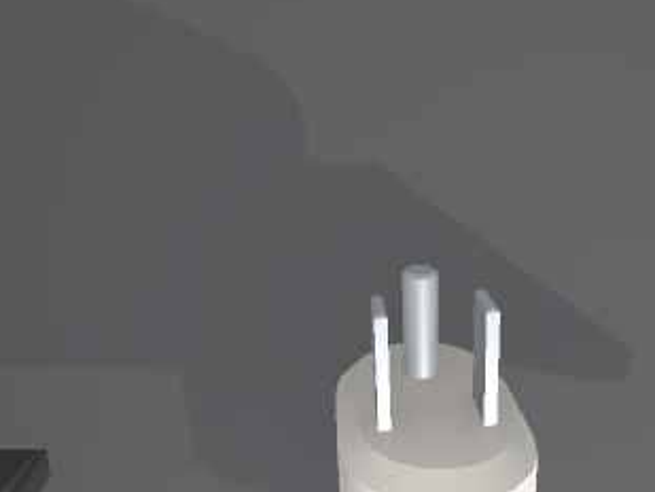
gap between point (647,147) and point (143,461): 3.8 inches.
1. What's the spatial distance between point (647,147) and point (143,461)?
3.8 inches
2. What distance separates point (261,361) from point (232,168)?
around 1.3 inches
